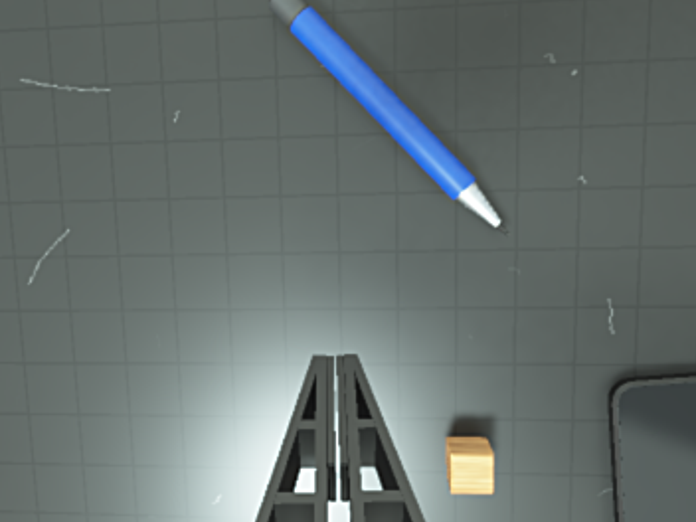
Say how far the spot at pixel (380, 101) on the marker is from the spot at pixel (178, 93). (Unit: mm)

95 millimeters

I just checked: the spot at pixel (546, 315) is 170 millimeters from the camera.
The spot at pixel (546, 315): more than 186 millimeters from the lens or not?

Nope

